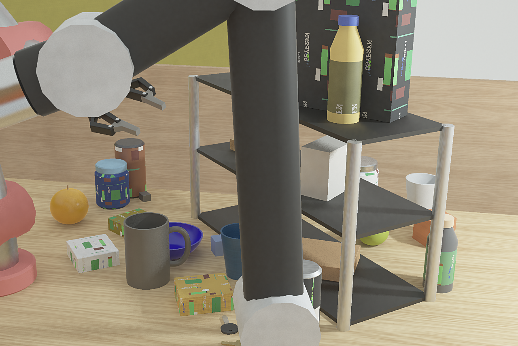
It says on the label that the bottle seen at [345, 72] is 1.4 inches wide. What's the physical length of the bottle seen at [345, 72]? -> 4.6 inches
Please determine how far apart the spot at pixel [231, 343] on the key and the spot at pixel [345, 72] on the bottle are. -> 12.4 inches
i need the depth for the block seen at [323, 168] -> 33.7 inches
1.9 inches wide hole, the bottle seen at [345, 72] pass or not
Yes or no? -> yes
